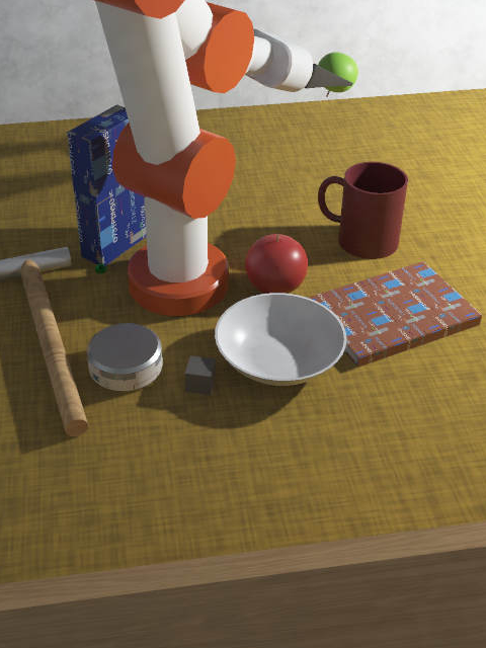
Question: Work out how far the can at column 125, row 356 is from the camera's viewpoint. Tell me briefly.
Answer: Roughly 99.4cm.

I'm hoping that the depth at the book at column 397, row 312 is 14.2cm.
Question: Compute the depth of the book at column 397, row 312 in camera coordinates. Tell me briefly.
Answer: 109cm or so.

